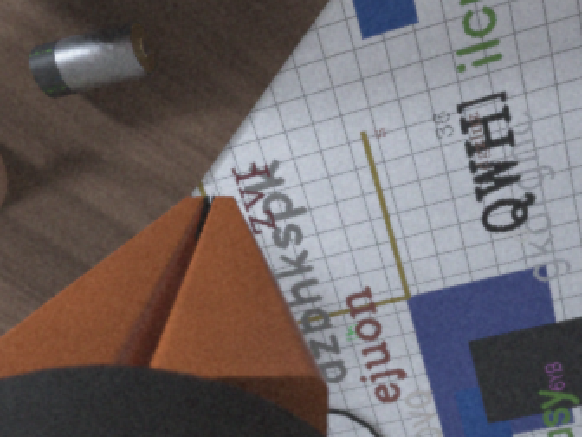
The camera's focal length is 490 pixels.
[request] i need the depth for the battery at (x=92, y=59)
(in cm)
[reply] 21.2 centimetres
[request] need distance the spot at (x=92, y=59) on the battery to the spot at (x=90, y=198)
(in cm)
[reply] 8.4 centimetres
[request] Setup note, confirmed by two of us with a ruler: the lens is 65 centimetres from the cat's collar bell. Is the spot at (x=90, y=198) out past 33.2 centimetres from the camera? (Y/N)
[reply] N
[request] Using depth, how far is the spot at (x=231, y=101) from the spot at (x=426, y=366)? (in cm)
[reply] 19.3 centimetres
